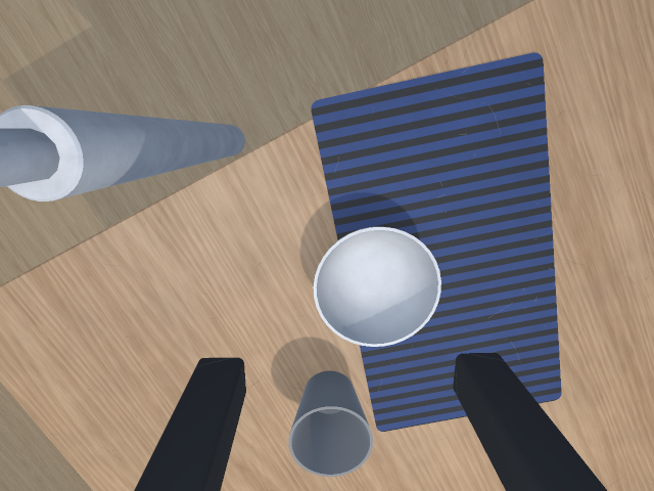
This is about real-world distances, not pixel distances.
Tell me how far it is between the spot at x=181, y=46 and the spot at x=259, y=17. 234 mm
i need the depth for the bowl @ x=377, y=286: 439 mm
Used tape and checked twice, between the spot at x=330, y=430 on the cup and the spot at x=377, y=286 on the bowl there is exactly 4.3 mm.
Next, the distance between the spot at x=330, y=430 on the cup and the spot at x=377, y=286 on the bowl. Roughly 177 mm. The 4.3 mm figure must have the wrong number or unit.
